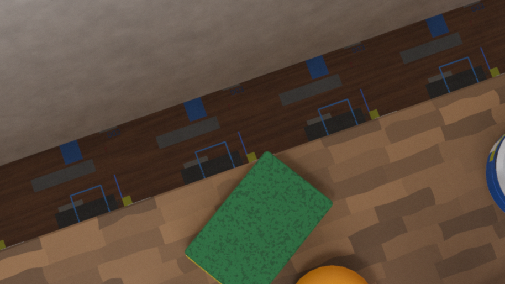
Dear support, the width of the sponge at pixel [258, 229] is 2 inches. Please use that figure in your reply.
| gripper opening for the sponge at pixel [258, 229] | 2 inches |
